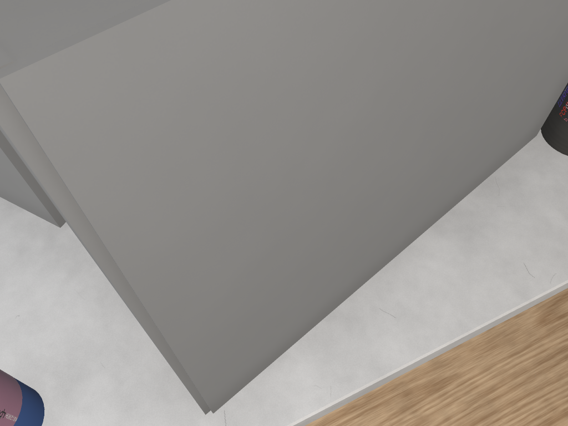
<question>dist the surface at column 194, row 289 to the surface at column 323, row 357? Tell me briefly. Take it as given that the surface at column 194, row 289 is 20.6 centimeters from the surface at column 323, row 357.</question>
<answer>The answer is 20.6 centimeters.</answer>
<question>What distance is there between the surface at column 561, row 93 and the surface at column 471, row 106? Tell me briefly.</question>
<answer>I get 22.5 centimeters.</answer>
